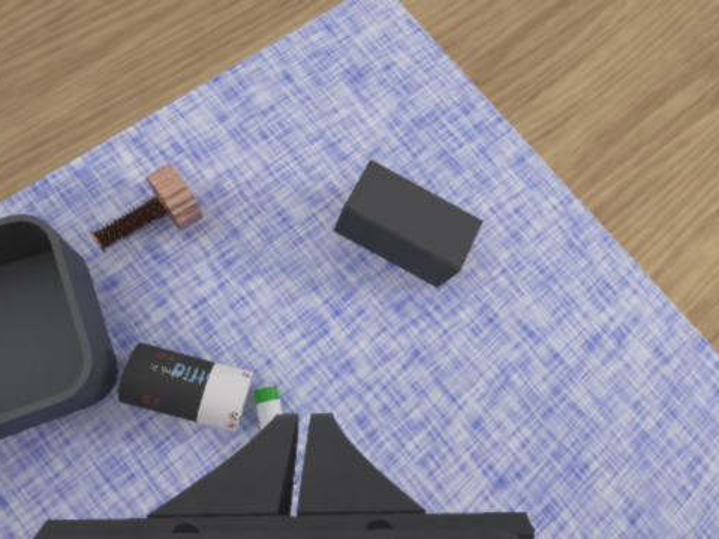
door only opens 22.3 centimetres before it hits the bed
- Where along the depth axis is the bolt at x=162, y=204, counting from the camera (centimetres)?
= 24.5
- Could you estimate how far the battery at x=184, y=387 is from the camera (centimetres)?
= 22
